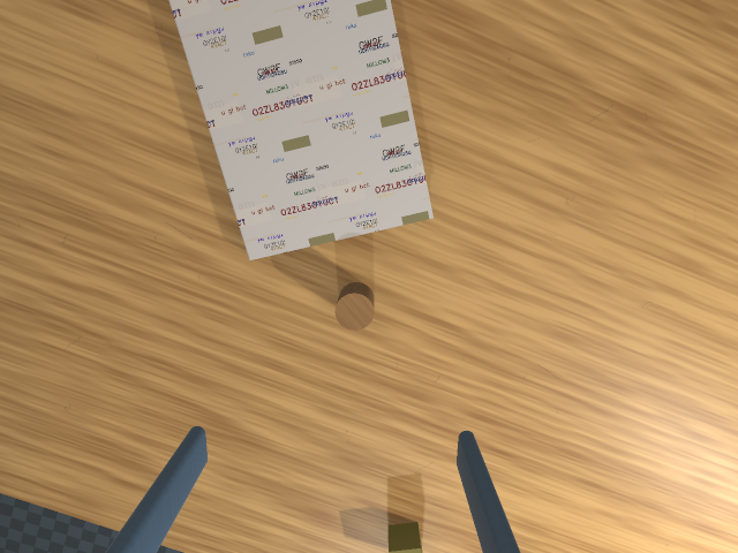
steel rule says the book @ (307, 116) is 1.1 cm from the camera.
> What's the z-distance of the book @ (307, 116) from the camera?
It looks closer to 28.3 cm, so I'd double-check that 1.1 cm.
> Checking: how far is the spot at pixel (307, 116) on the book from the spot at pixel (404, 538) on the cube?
Around 34.5 cm.
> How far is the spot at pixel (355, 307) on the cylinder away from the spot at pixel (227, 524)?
Looks like 24.7 cm.
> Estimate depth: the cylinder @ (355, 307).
29.8 cm.
